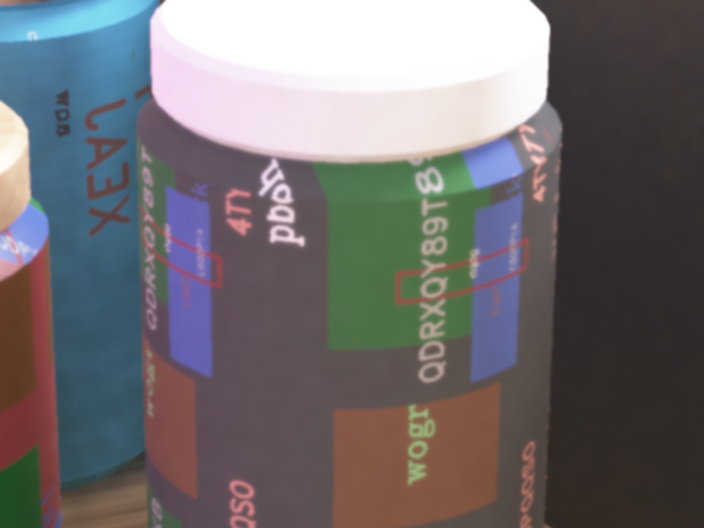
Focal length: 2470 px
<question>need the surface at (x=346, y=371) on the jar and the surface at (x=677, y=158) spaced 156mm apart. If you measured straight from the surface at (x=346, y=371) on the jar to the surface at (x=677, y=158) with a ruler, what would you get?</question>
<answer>~110mm</answer>
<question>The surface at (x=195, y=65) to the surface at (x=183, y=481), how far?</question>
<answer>~77mm</answer>
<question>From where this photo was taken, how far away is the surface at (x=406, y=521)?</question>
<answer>~425mm</answer>
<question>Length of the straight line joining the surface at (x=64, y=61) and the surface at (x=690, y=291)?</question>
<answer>~139mm</answer>
